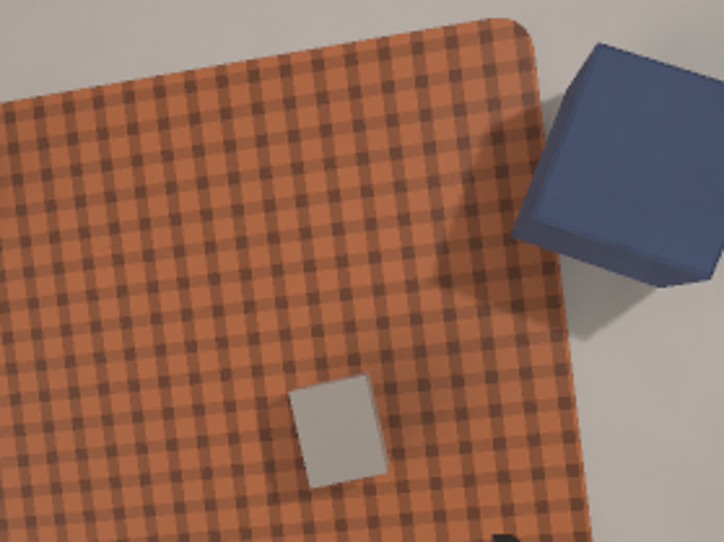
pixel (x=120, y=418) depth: 31 cm
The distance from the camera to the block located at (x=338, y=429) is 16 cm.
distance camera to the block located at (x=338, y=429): 16 cm
